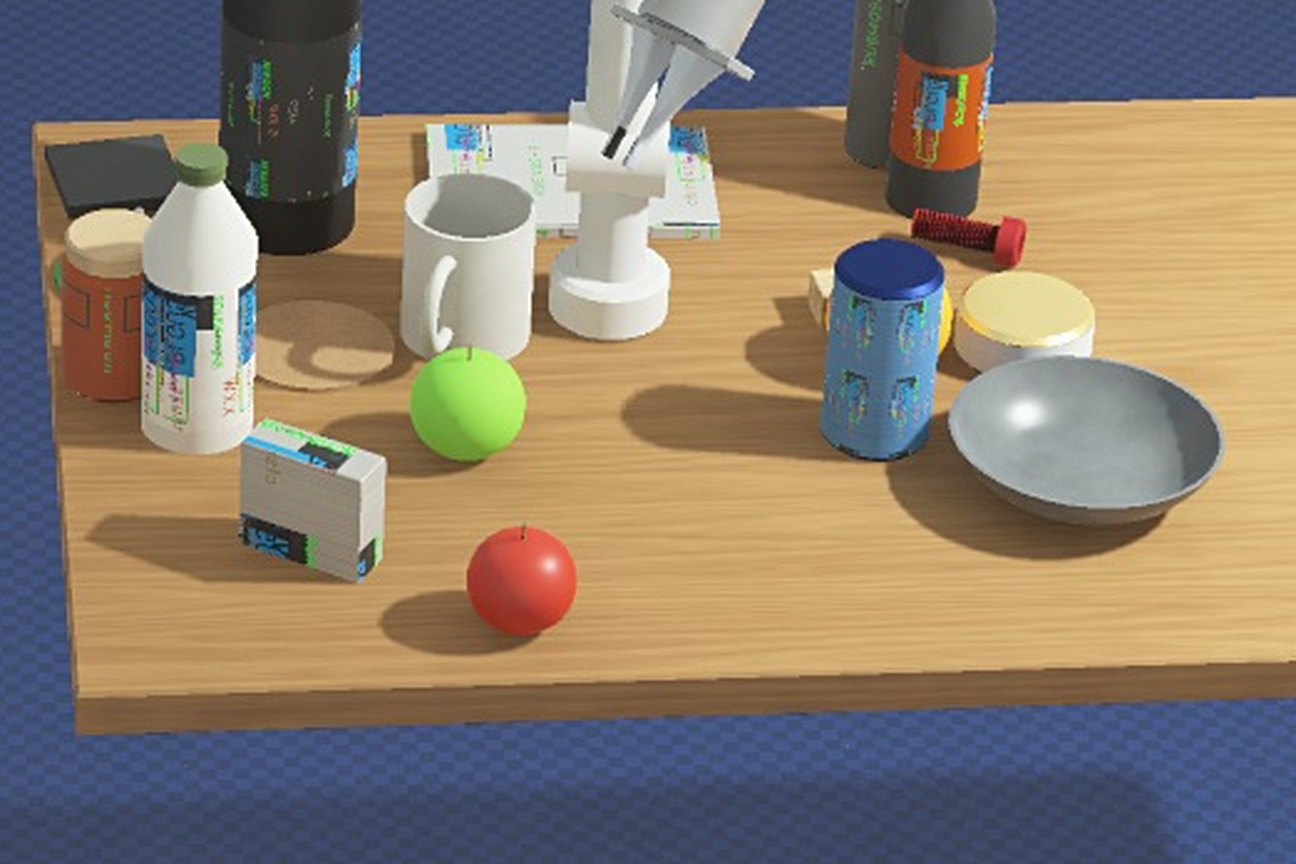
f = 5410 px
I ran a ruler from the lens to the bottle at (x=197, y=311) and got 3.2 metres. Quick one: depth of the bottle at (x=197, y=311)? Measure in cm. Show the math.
Depth ≈ 320.0 cm (from the question)
No estimate is needed, so the answer is 320.0 cm.
